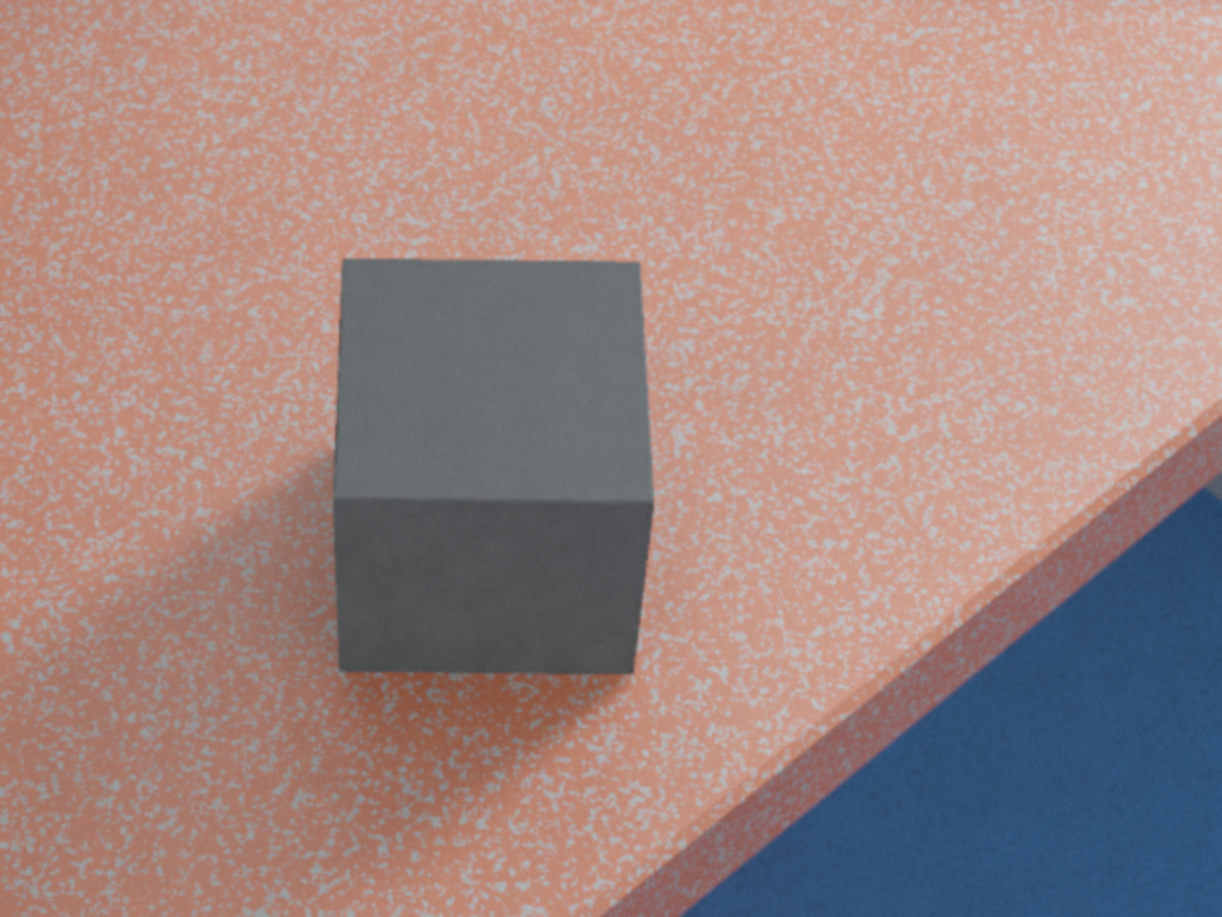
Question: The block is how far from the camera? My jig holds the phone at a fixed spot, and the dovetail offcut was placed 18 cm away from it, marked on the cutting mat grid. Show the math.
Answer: Real size: about 5.1 cm
Opposite edges: (334, 466), (651, 466)
Size in pixels = 651 - 334 = 317 px
Focal length: about 2670 px
Distance = focal length * real size / size in pixels = 2670 * 5.1 / 317 = 43.0 cm
